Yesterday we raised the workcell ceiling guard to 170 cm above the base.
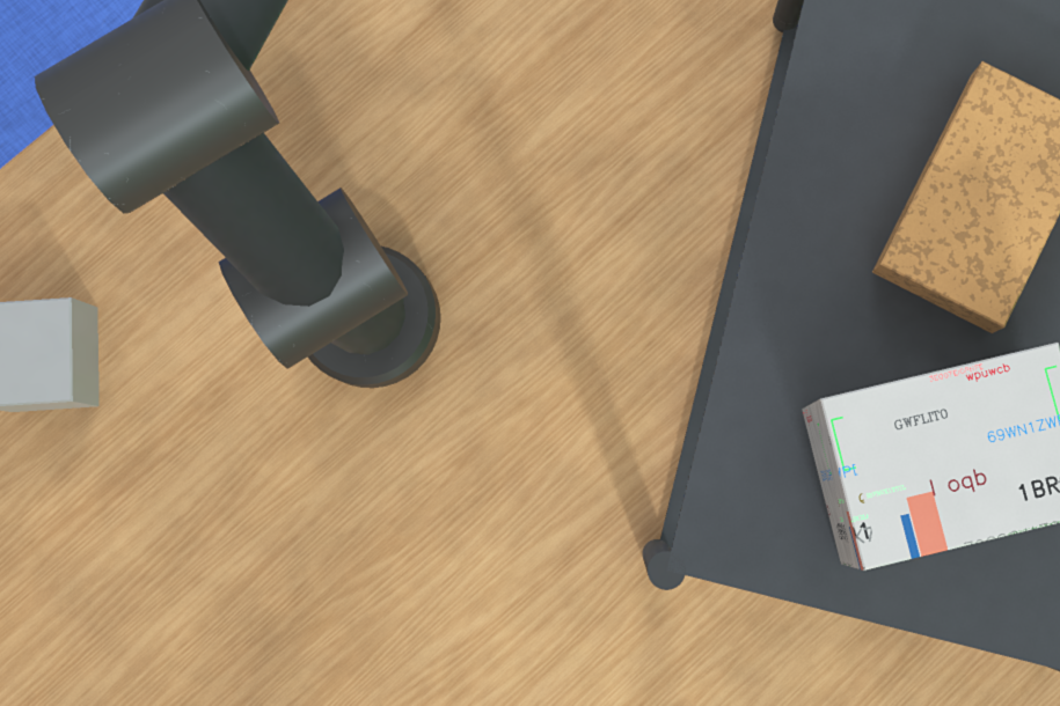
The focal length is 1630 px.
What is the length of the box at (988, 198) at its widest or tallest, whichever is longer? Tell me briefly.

Roughly 10.8 cm at its longest.

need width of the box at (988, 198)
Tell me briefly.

The box at (988, 198): about 6.2 cm.

